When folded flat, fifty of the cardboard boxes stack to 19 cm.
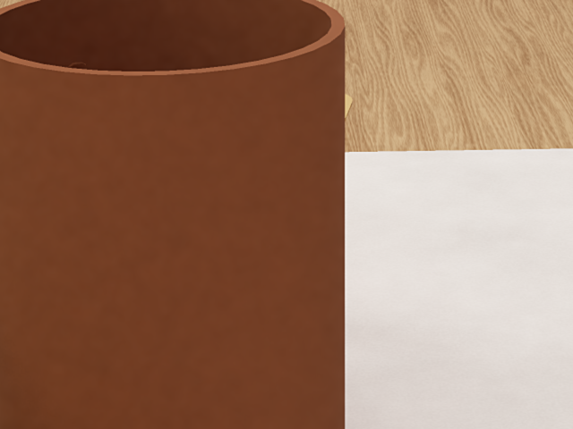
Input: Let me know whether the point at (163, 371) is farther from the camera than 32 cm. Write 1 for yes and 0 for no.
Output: 1
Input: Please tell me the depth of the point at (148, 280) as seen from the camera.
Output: 41 cm
